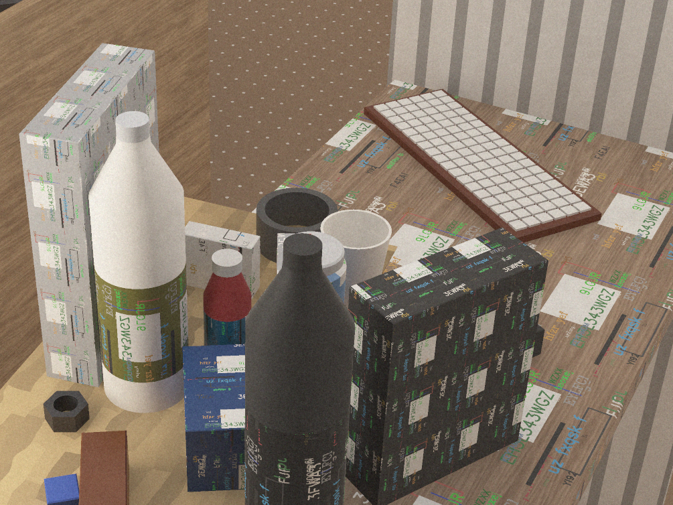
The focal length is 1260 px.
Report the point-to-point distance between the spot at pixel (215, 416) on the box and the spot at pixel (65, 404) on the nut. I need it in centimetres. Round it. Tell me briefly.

Roughly 19 centimeters in a straight line.

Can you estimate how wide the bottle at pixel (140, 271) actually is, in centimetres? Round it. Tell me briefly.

9 centimeters wide.

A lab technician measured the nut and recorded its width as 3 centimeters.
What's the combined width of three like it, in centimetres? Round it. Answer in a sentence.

That comes to 9 centimeters.

